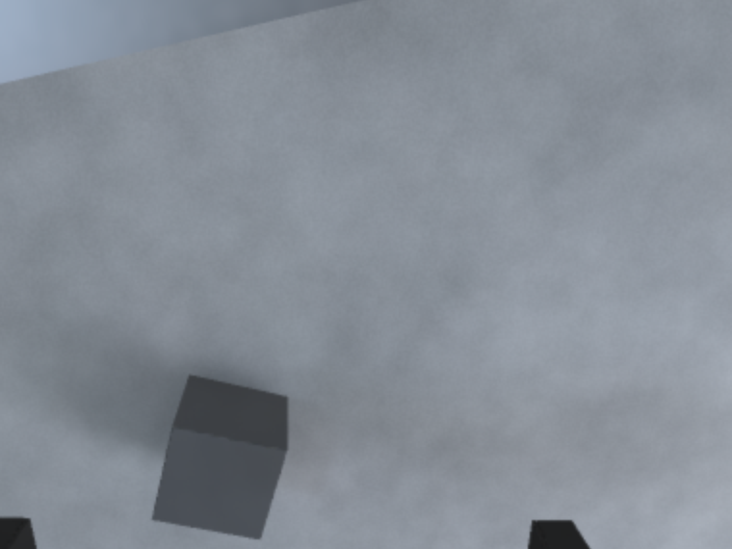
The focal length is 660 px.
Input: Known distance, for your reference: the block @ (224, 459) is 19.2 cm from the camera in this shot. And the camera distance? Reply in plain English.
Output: No need to estimate: it's 19.2 cm.
